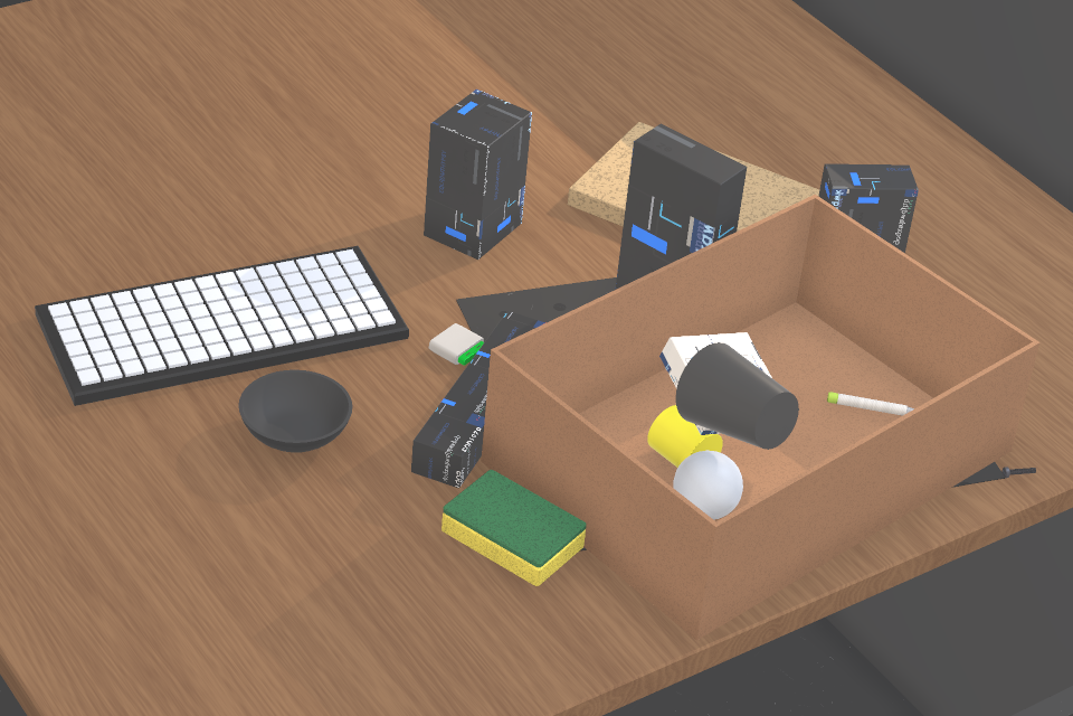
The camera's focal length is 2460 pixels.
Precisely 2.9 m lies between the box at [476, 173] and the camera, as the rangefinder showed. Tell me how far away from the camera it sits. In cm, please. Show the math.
Distance ≈ 290.0 cm (from the question)
There's nothing to calculate: the depth is 290.0 cm.
